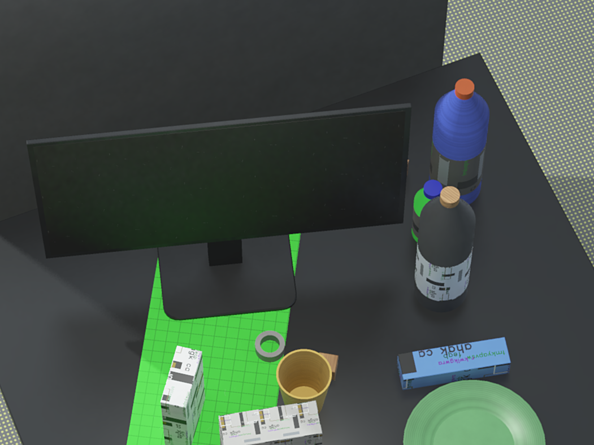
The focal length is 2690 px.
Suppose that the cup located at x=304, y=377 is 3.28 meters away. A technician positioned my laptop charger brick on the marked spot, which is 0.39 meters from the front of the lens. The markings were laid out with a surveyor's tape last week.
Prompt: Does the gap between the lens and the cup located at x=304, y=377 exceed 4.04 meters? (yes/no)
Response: no

